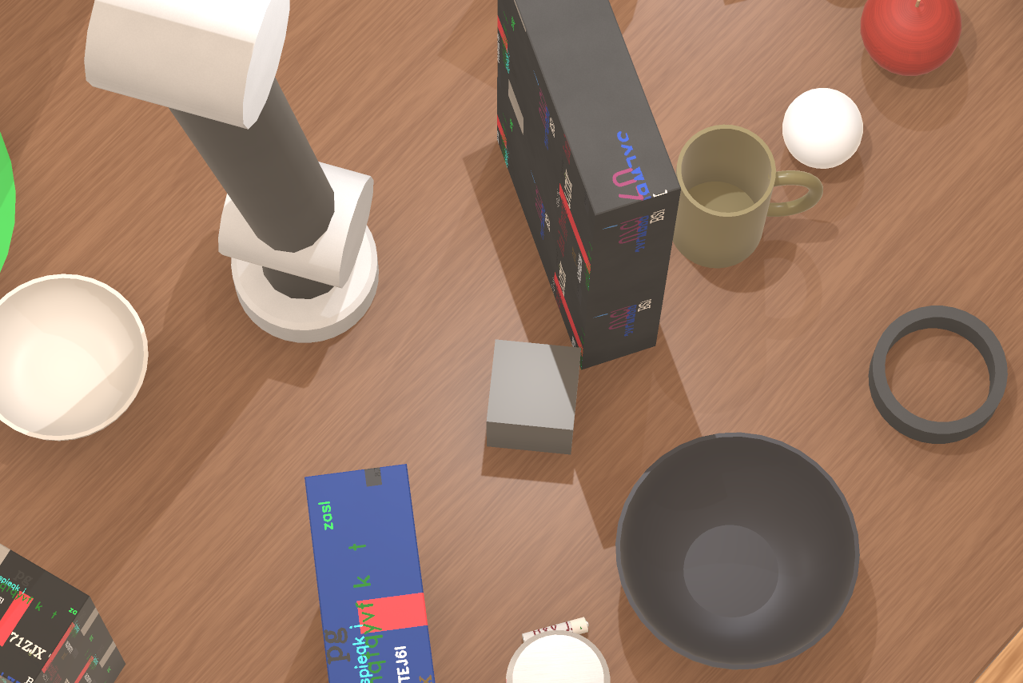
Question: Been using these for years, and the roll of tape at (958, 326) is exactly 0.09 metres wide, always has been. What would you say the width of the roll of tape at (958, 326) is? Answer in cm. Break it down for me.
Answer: True size = 9.0 cm (given)
So the width is 9.0 cm.
